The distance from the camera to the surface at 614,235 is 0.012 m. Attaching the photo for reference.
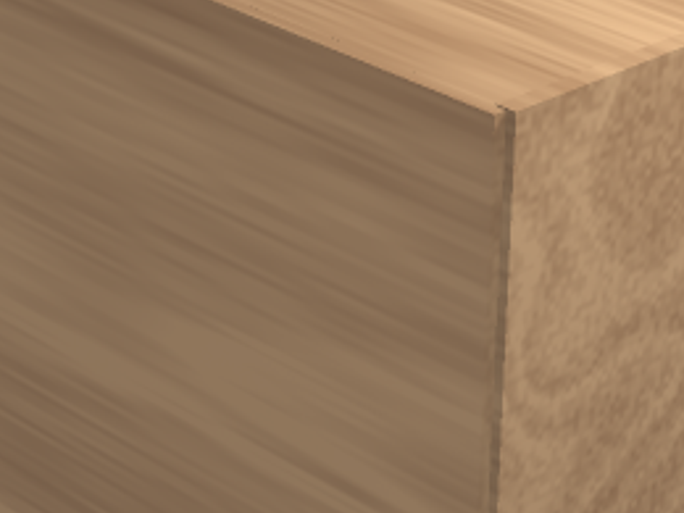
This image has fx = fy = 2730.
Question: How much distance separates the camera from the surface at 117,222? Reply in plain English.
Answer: It's roughly 0.662 m from the lens.

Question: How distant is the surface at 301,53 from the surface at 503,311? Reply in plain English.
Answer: My estimate is 0.072 m.

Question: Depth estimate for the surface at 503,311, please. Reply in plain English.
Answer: It's roughly 0.576 m from the lens.

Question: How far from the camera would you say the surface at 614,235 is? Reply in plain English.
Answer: I think there's been a mix-up: it looks like 0.593 m, not 0.012 m.

